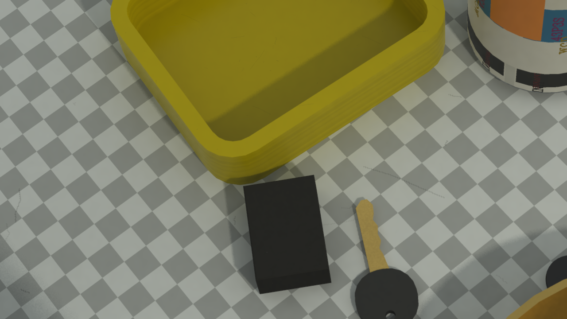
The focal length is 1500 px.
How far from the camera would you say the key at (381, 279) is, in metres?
About 0.594 meters from the camera.
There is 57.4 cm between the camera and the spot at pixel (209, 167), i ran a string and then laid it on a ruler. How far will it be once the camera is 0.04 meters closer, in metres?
It works out to 0.534 meters.
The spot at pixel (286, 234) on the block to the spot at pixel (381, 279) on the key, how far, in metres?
It comes to 0.038 meters.
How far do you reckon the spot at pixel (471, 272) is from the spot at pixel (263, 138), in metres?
It comes to 0.091 meters.
